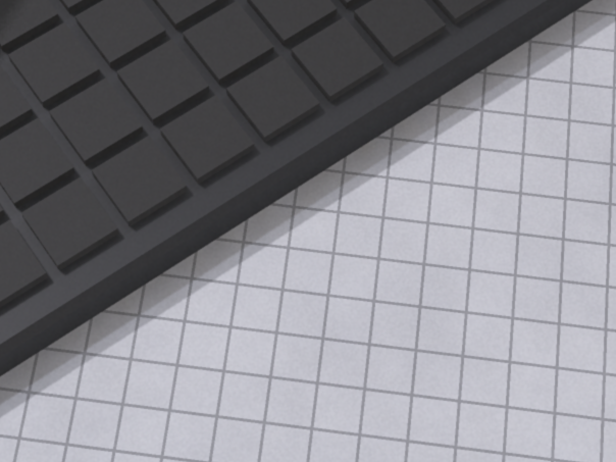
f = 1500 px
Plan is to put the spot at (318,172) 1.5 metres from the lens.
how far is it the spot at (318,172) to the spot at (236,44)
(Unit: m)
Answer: 0.037 metres
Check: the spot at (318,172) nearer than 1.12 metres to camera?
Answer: yes
